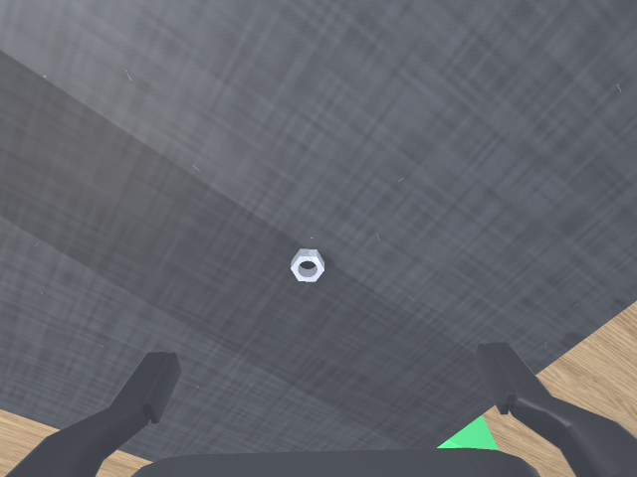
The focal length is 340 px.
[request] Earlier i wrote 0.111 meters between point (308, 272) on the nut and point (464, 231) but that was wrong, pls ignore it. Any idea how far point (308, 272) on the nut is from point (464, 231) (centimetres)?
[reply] around 10.6 centimetres
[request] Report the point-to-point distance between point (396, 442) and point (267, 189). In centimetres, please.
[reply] around 27.2 centimetres
